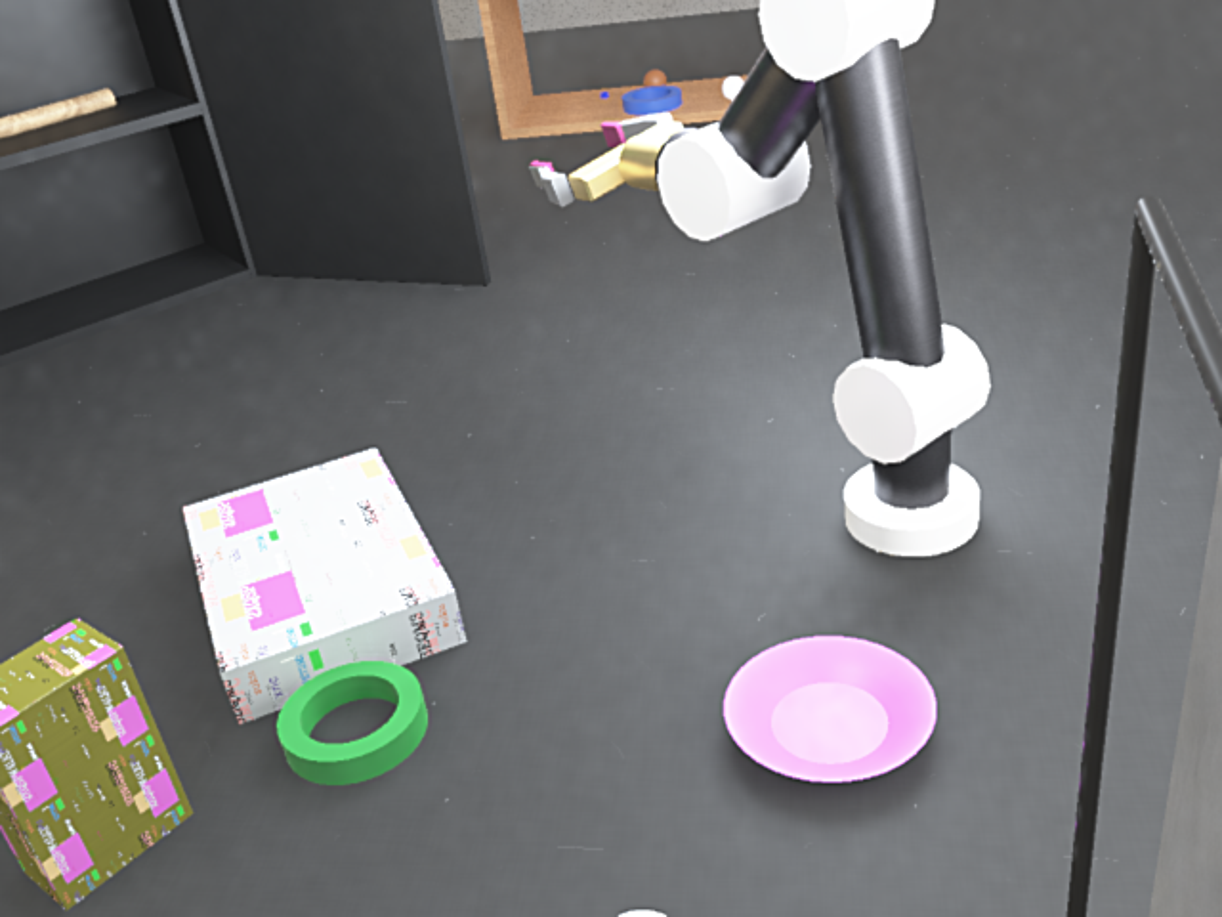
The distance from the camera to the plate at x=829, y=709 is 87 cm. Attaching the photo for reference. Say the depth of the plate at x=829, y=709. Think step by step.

Depth ≈ 87.0 cm (as stated)
Answer: 87.0 cm
